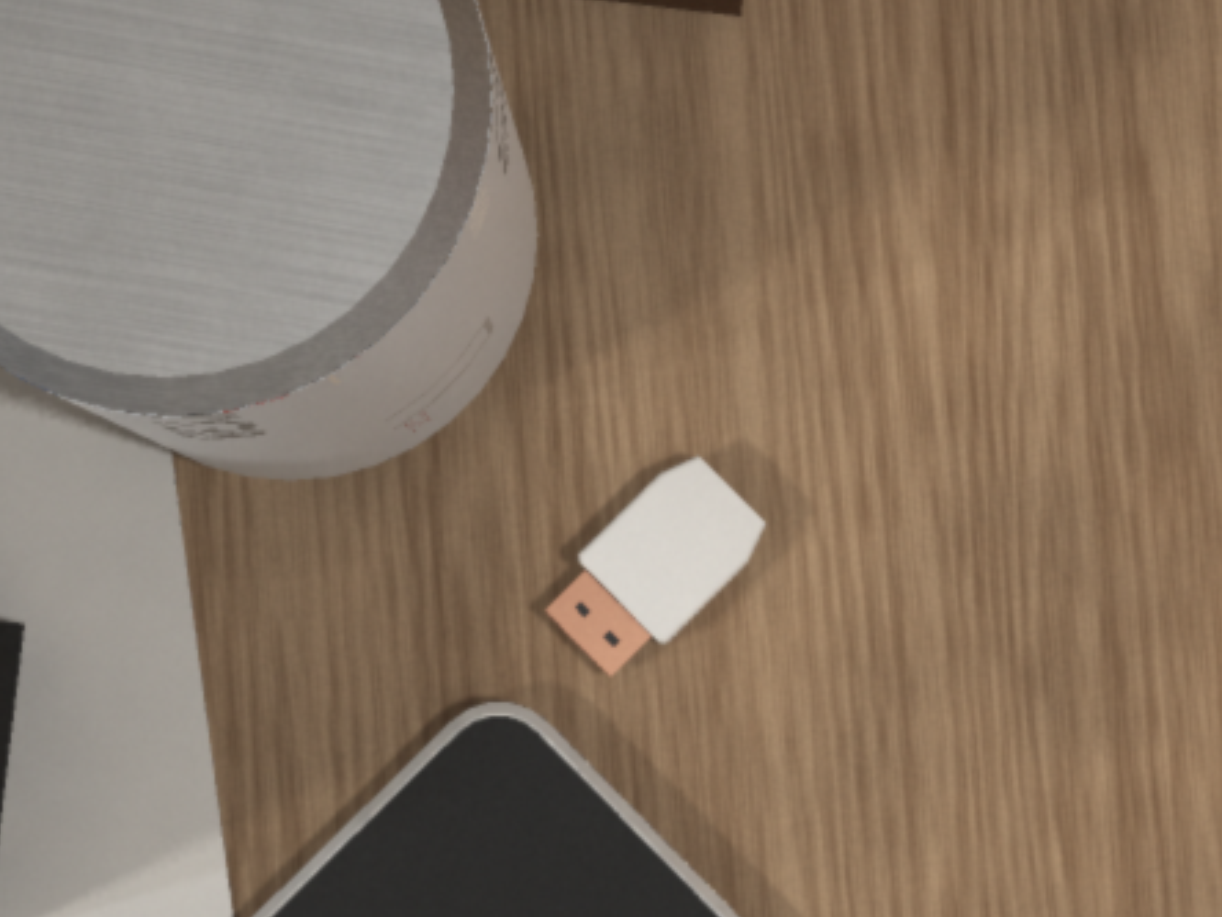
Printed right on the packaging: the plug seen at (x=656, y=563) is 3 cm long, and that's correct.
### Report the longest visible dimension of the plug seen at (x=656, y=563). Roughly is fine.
3 cm

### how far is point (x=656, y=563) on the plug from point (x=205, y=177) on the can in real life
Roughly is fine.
11 cm

